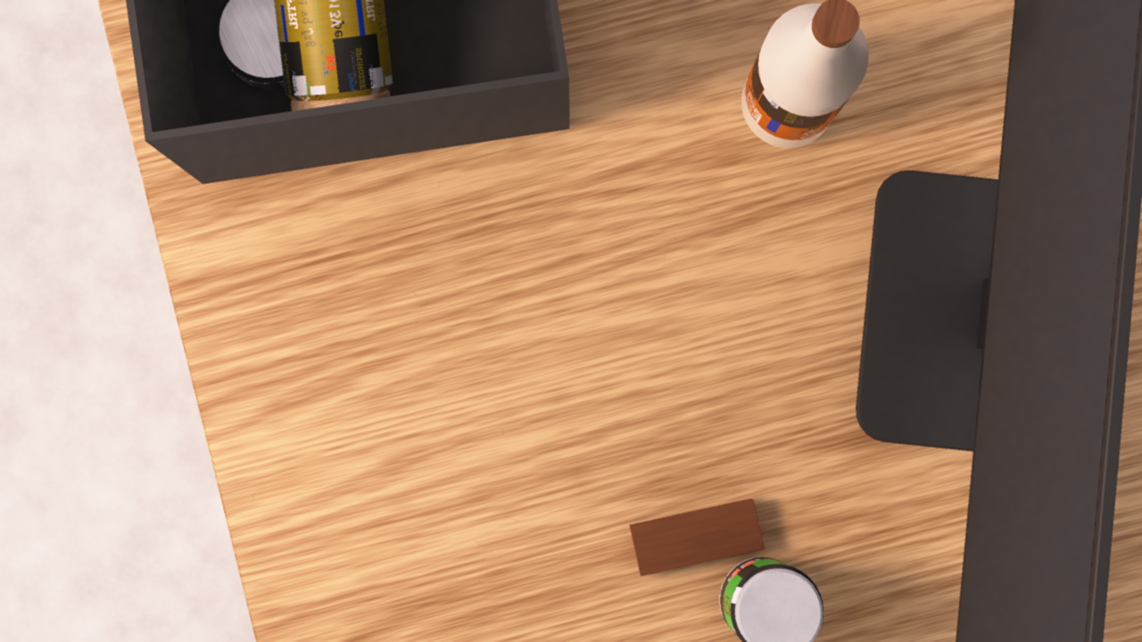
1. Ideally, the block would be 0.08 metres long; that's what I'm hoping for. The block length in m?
0.1 metres.
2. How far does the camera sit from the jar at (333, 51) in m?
1.52 metres.
